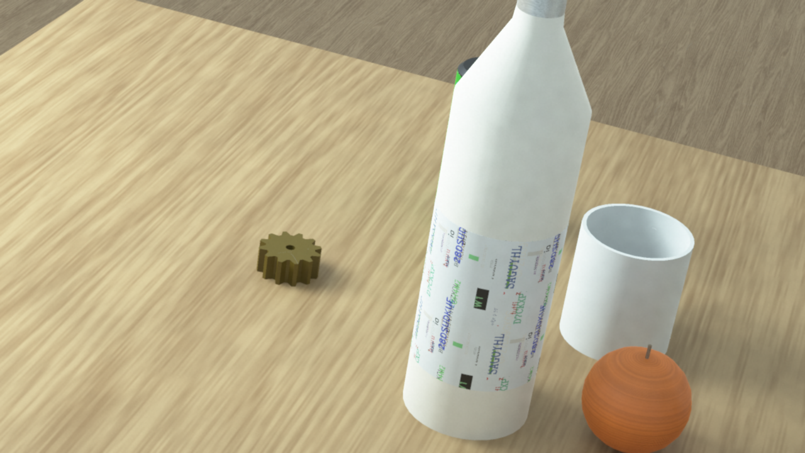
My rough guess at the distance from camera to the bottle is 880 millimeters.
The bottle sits 1083 millimeters from the camera.
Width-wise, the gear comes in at 47 millimeters.
